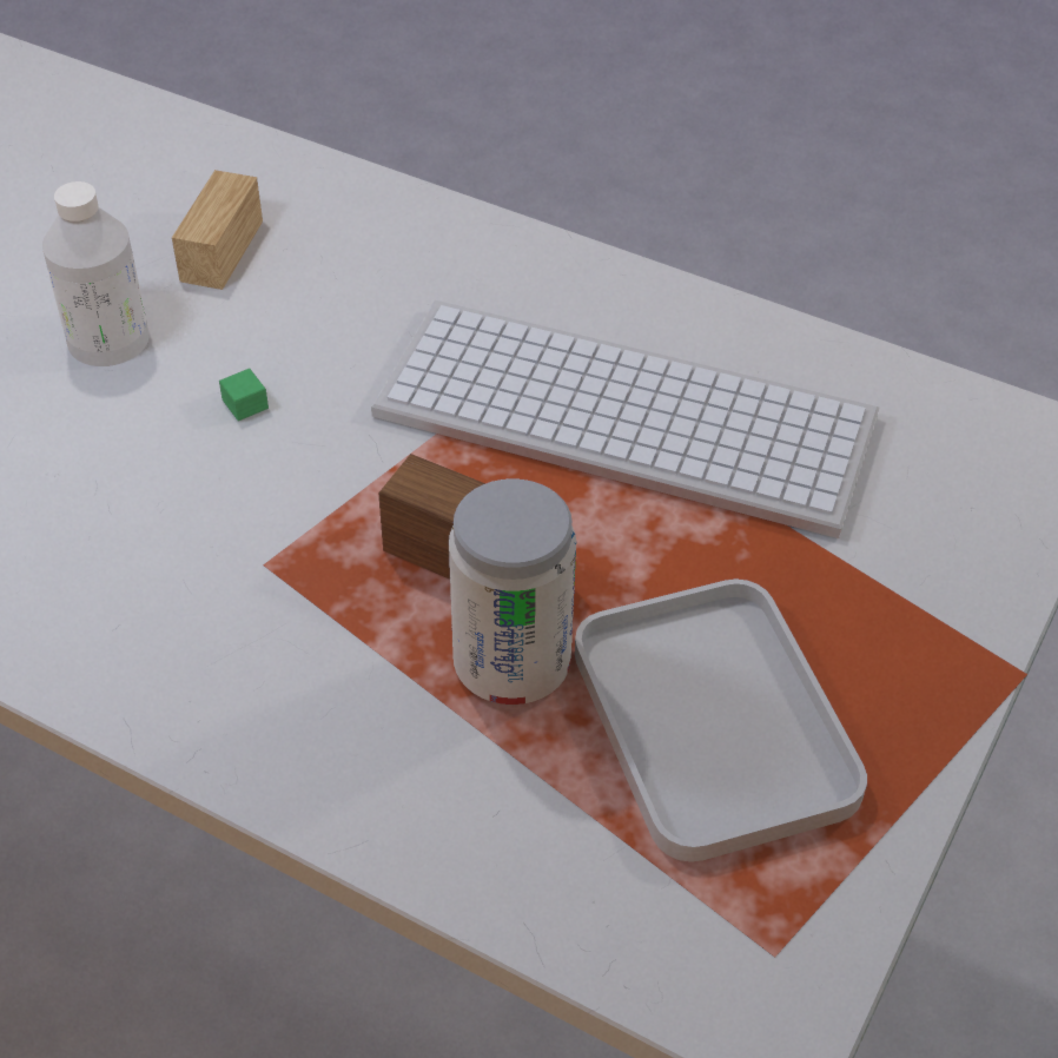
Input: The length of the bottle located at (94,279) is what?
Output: 0.148 m.
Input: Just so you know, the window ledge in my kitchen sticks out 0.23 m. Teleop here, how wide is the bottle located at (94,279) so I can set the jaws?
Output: 0.062 m.
